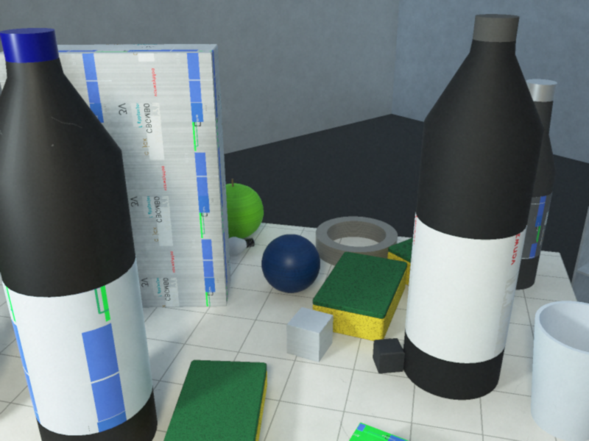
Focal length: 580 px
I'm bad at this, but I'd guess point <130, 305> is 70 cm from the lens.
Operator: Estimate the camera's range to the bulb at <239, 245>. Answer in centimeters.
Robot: 73.4 cm.
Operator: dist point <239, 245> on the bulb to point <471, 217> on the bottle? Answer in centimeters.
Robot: 36.3 cm.
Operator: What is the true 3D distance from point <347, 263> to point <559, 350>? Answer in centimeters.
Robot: 26.9 cm.
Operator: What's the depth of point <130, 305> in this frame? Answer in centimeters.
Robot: 40.6 cm.
